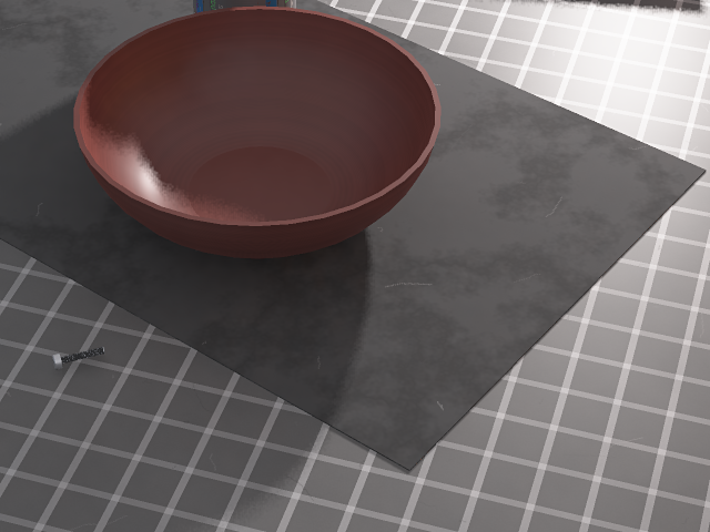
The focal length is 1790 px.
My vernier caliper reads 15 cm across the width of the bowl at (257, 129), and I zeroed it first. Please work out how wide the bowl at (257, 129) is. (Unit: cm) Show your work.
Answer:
Physical size = 15.0 cm (from the question)
So the width is 15.0 cm.
